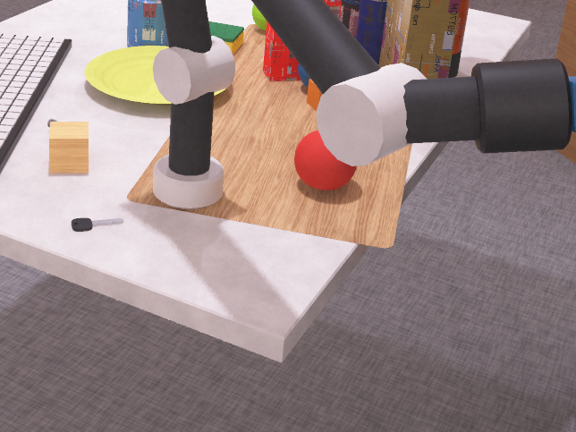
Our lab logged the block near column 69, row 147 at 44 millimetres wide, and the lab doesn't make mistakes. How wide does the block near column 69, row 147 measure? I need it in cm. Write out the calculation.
Real size = 4.4 cm (as stated)
No estimate is needed, so the answer is 4.4 cm.
